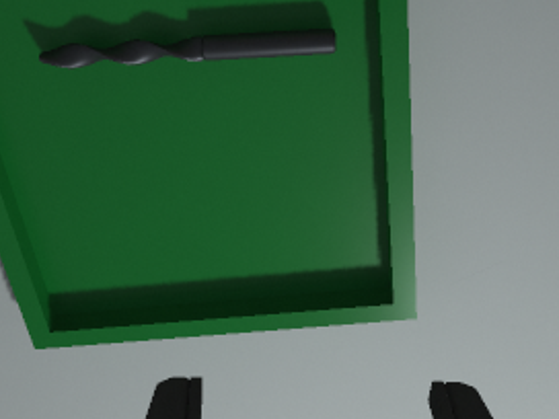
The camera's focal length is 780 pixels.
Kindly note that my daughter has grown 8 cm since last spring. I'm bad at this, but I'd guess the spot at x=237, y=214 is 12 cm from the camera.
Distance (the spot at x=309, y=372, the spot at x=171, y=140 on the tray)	11 cm.
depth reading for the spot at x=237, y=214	24 cm.
